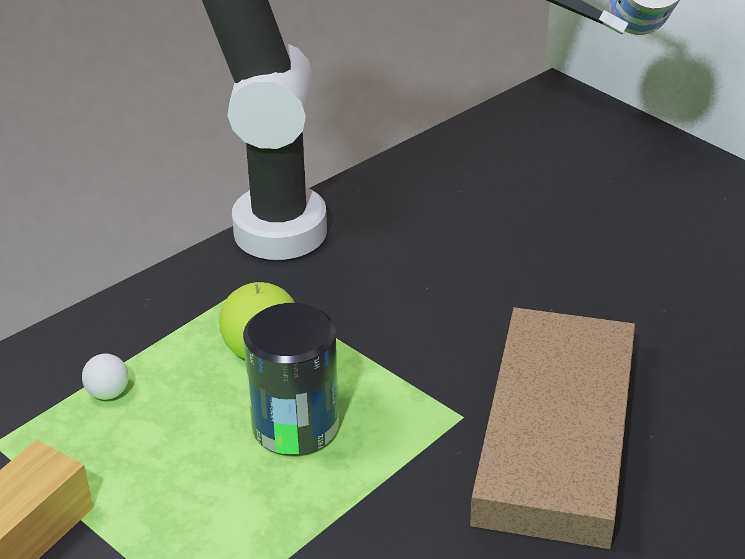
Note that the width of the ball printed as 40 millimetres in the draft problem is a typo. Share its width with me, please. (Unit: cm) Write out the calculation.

Depth ≈ 111.0 cm
Endpoints: (89, 392), (121, 360)
Size in pixels = √((121 − 89)² + (392 − 360)²) = 45 px
Focal length ≈ 1290 px
Real size = depth × size in pixels ÷ focal length = 111.0 × 45 ÷ 1290 = 3.9 cm
